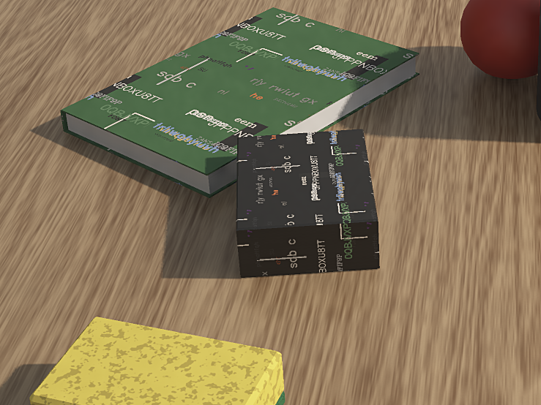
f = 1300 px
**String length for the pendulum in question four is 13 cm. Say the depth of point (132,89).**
79.5 cm

